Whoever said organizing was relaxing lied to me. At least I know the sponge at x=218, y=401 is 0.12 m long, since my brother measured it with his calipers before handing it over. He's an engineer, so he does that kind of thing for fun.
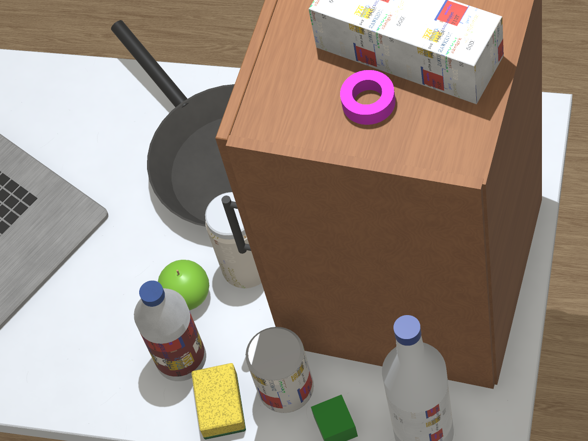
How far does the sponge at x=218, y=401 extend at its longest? 0.12 m.
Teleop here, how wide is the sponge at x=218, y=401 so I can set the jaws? Approx. 0.08 m.
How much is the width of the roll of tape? Approx. 0.07 m.
